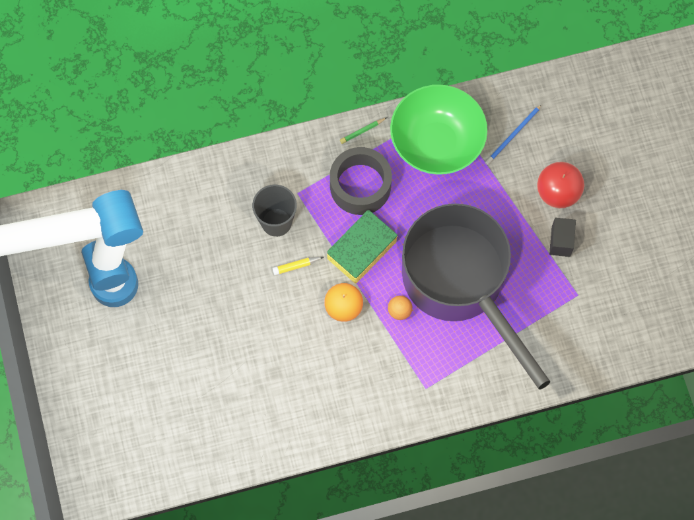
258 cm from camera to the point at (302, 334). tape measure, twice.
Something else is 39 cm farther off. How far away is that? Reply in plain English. It works out to 297 cm.
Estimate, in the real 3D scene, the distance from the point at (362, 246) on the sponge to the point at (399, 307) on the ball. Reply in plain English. Straight line: 12 cm.
